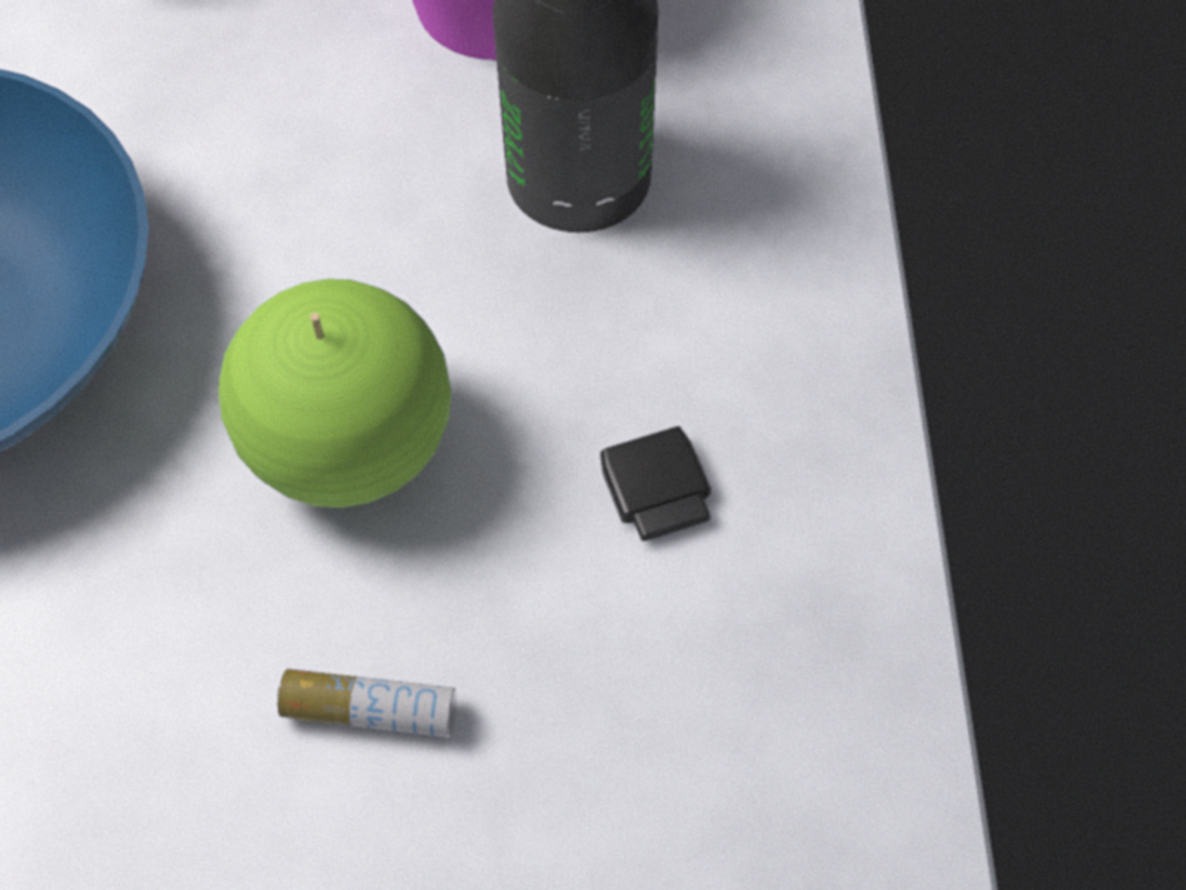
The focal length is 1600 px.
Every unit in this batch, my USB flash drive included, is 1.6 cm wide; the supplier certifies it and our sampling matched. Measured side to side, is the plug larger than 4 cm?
no
